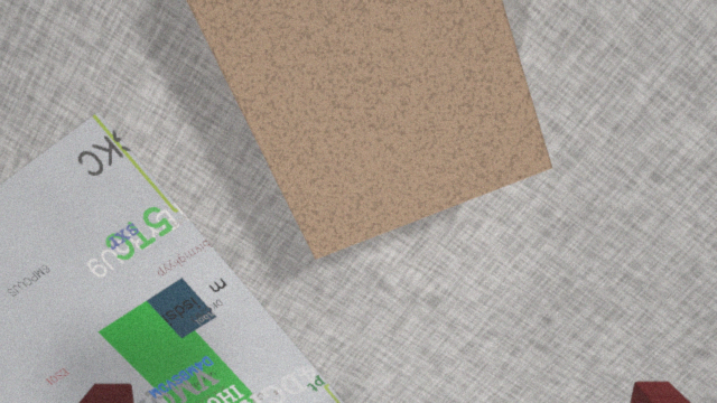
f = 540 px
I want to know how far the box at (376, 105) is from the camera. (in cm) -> 18.2 centimetres, roughly.
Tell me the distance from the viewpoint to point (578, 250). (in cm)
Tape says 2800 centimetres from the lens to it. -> That 2800 centimetres doesn't fit this picture. I'd estimate 27.3 centimetres.
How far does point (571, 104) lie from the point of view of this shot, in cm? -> 24.7 centimetres or so.
